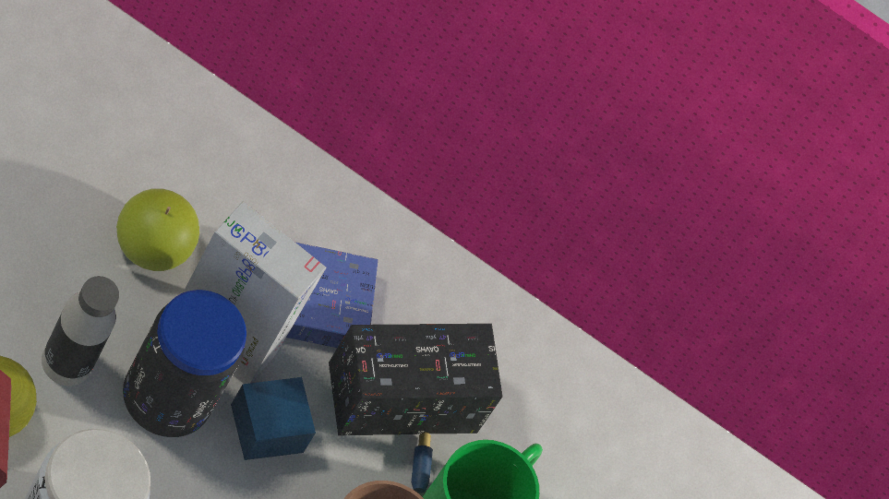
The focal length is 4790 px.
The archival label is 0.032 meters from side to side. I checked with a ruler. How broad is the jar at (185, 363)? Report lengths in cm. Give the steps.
Distance ≈ 377.7 cm
Endpoints: (143, 341), (226, 385)
Size in the image = √((226 − 143)² + (385 − 341)²) = 94 px
Real size = distance × size in the image / focal length = 377.7 × 94 / 4790 = 7.4 cm
